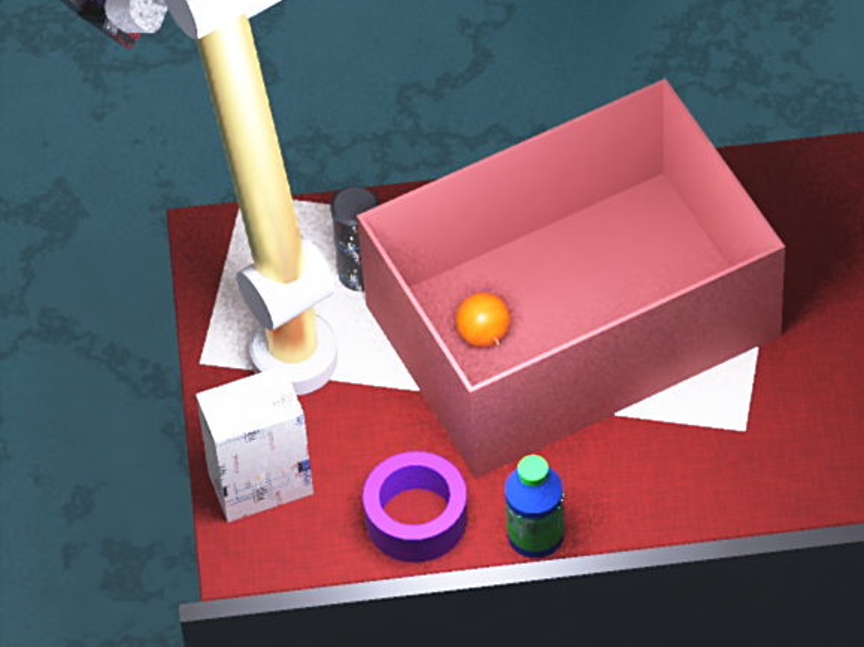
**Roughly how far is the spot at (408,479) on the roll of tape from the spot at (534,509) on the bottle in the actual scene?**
~0.18 m.

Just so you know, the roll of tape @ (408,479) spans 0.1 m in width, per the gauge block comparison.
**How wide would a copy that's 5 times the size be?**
0.5 m.

